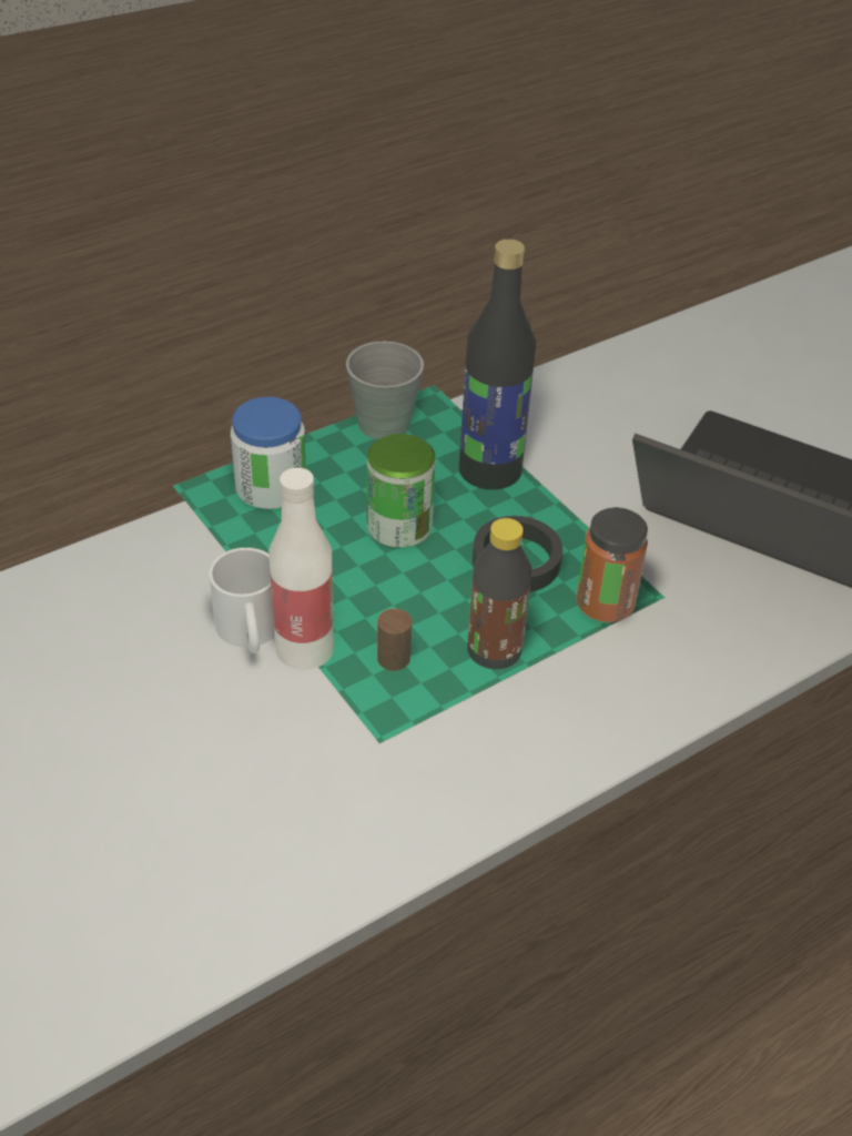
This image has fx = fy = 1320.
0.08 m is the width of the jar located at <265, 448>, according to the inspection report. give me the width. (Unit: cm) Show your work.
Real size ≈ 8.0 cm (from the question)
There's nothing to calculate: the width is 8.0 cm.
